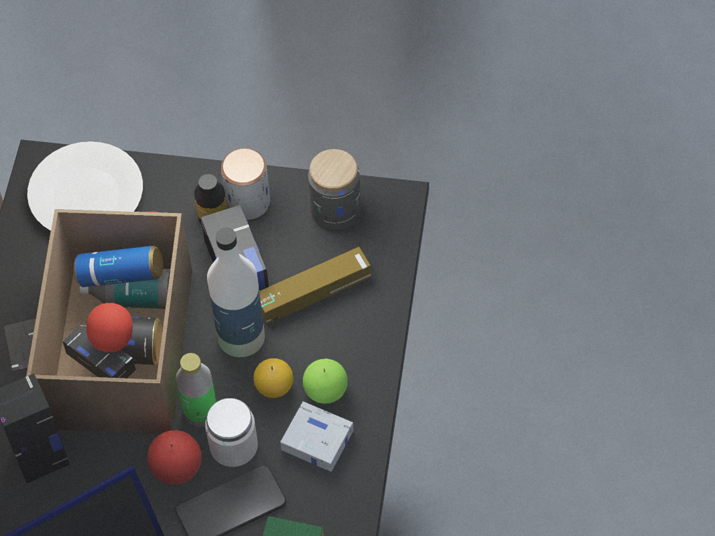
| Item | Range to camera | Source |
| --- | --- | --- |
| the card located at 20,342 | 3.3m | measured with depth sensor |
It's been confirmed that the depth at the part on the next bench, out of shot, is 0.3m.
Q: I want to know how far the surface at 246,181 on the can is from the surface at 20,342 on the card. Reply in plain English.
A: I get 0.5m.
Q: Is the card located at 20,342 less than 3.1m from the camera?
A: nope
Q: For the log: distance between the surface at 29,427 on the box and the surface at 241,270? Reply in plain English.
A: Straight line: 0.4m.
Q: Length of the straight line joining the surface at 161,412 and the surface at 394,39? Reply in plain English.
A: I get 1.7m.
